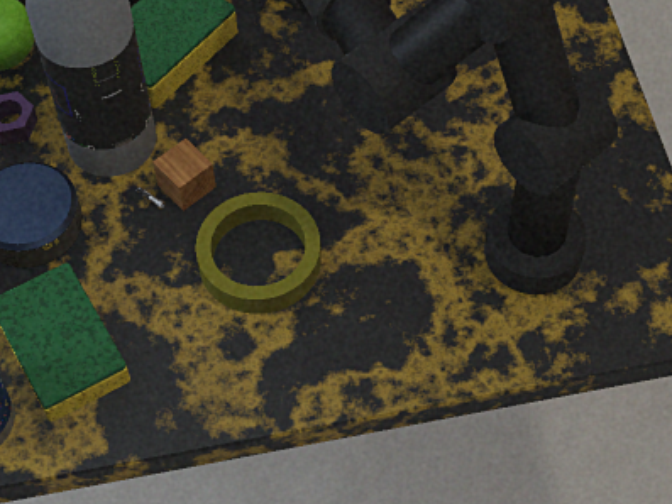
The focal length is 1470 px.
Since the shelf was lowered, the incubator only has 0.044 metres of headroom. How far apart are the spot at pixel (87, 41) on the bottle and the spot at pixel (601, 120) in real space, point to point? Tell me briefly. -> About 0.381 metres.
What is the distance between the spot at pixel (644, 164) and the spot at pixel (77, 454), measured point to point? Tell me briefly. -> Roughly 0.522 metres.
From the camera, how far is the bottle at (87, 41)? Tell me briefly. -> 1.083 metres or so.
